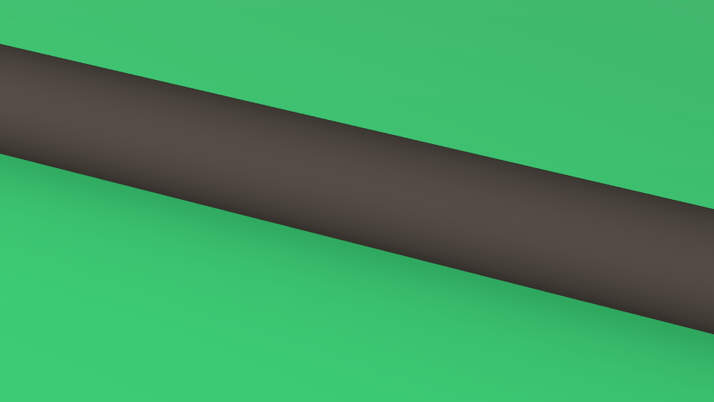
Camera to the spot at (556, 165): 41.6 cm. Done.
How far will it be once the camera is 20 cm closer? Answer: 21.6 cm.
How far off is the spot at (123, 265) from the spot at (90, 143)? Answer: 3.1 cm.
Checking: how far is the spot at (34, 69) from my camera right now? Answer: 38.9 cm.
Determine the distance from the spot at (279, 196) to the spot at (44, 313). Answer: 5.3 cm.
